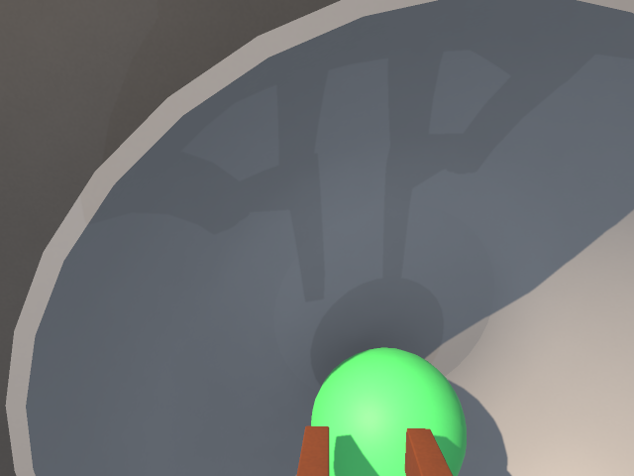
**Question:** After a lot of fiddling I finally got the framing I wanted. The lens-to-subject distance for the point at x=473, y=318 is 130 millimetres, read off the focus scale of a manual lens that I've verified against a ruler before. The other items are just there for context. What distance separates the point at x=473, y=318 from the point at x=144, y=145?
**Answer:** 106 millimetres

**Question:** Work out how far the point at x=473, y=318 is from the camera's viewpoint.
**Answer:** 130 millimetres

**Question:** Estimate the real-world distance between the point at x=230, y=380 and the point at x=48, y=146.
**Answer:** 70 millimetres

